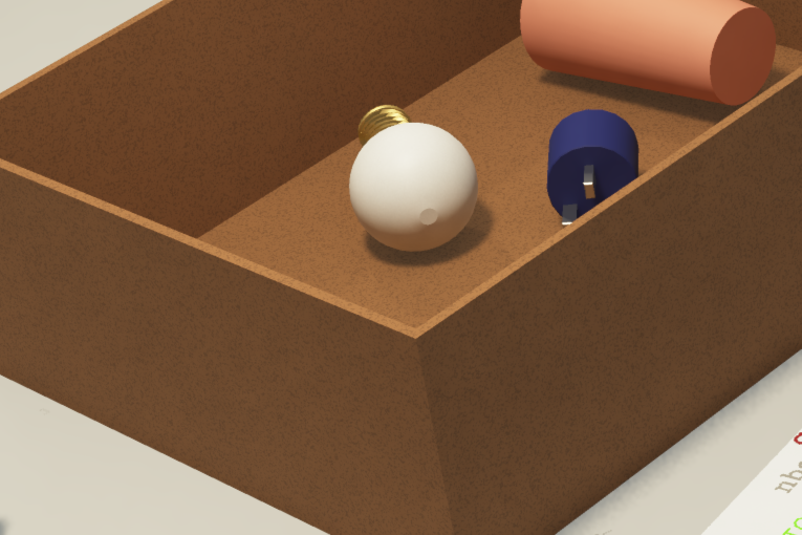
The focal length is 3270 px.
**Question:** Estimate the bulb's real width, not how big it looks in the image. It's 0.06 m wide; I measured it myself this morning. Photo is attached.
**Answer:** 0.06 m

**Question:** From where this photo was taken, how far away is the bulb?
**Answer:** ~1.53 m

